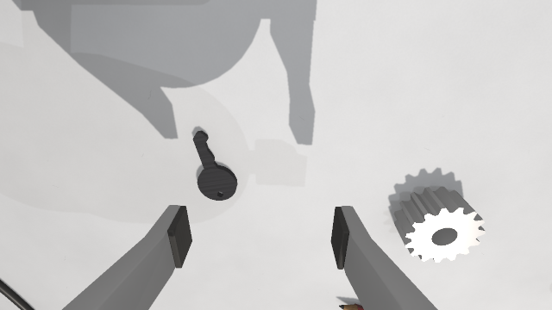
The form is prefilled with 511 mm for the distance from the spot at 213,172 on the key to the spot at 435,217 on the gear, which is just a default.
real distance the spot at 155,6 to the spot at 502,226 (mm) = 228
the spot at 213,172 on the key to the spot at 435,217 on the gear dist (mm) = 123
